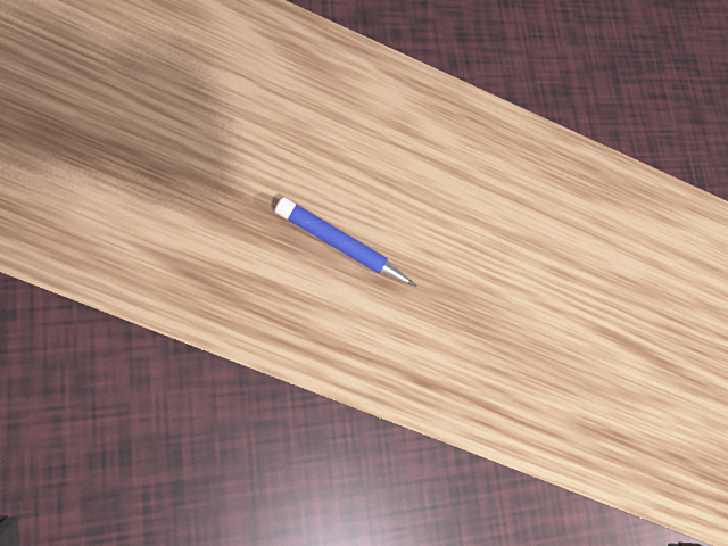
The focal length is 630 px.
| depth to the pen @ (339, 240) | 36 cm |
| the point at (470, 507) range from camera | 35.2 cm |
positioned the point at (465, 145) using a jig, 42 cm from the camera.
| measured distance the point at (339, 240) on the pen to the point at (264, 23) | 15.6 cm |
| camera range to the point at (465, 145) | 42 cm |
